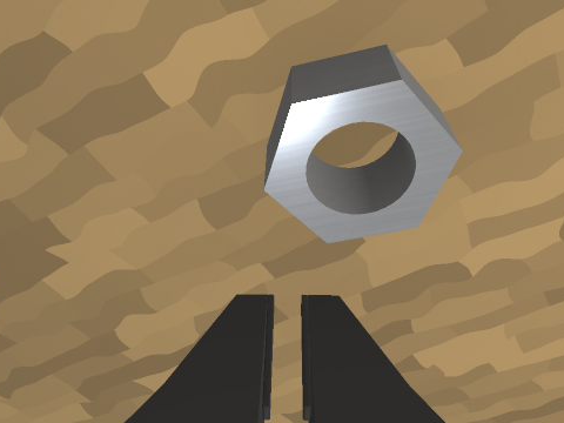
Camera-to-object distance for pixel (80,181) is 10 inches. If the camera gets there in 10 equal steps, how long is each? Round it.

That would be 1 inch.

